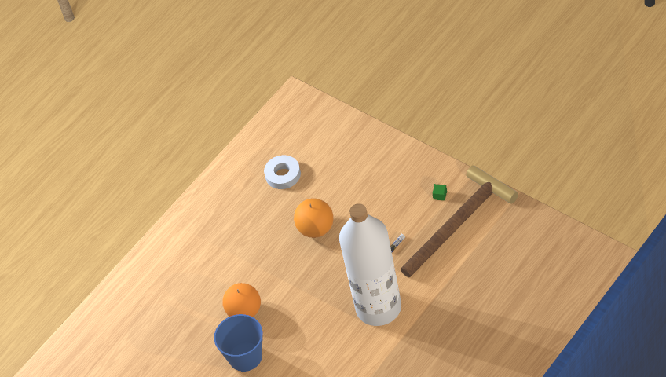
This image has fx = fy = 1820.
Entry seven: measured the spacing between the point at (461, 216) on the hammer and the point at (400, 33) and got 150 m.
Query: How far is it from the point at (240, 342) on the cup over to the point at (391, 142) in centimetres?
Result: 54 cm.
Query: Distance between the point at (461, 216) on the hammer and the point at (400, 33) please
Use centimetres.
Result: Roughly 149 cm. The 150 m figure must have the wrong number or unit.
